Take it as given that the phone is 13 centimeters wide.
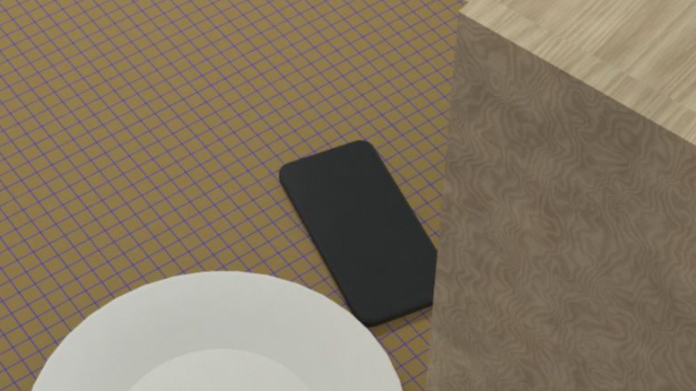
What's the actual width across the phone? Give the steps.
Physical size = 13.0 cm (given)
So the width is 13.0 cm.
